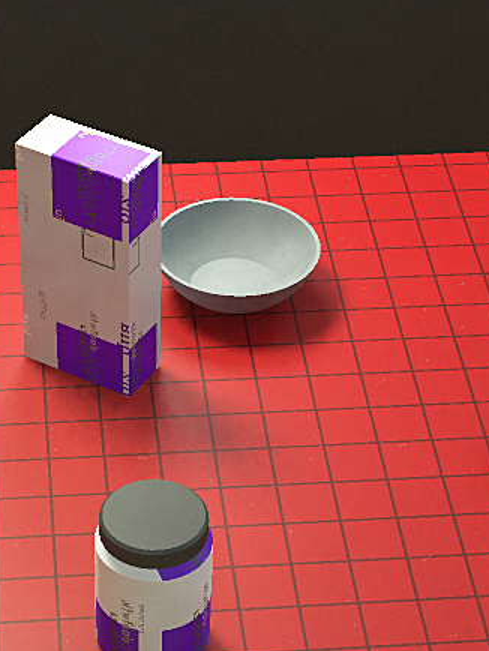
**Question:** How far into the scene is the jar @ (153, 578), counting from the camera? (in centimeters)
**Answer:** Estimated at 112.7 centimetres.

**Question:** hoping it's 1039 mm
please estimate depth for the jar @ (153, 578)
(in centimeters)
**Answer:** The camera is 112.7 centimetres from the jar @ (153, 578).

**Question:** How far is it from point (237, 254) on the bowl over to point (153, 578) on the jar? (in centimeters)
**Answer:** I get 43.5 centimetres.

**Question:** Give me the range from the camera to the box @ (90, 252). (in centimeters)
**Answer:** Roughly 132.6 centimetres.

